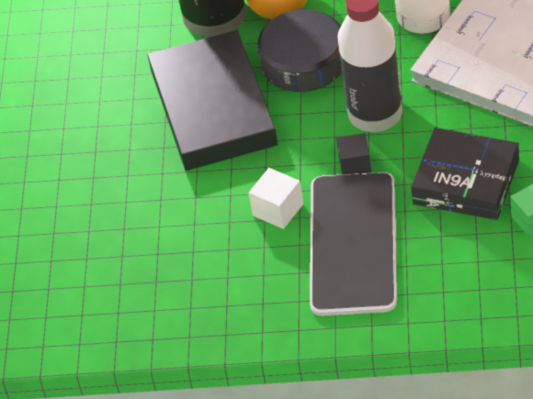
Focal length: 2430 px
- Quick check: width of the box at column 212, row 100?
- Looks like 0.09 m.
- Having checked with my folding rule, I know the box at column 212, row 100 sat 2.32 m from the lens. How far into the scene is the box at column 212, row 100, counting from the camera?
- Based on your figure, 2.32 m.
